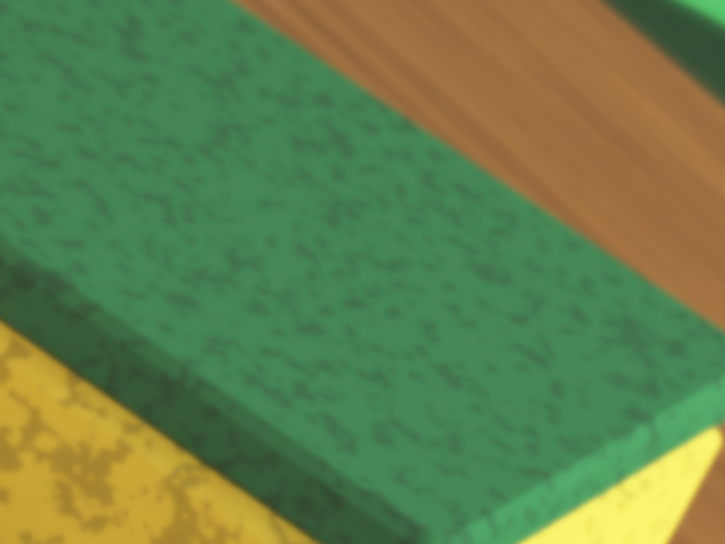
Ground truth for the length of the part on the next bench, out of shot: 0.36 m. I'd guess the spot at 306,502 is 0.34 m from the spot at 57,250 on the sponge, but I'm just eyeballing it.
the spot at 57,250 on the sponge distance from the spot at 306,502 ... 0.028 m.
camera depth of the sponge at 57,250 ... 0.515 m.
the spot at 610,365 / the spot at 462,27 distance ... 0.116 m.
